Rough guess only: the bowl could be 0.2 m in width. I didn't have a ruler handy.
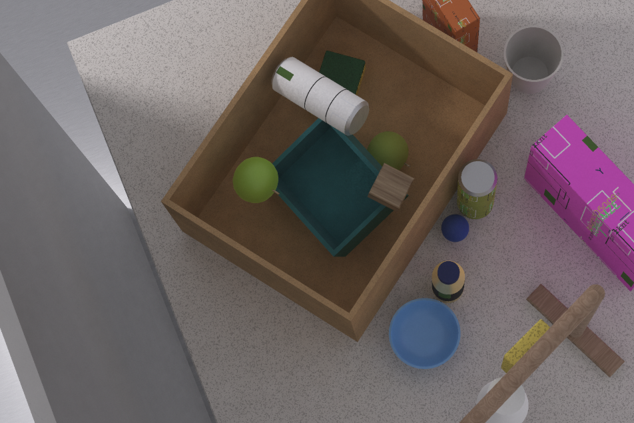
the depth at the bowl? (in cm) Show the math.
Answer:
Actual size ≈ 9.9 cm
Edges: (399, 358), (449, 308)
Size in the image = √((449 − 399)² + (358 − 308)²) = 71 px
Focal length ≈ 1470 px
Depth = focal length × actual size ÷ size in the image = 1470 × 9.9 ÷ 71 = 205.0 cm
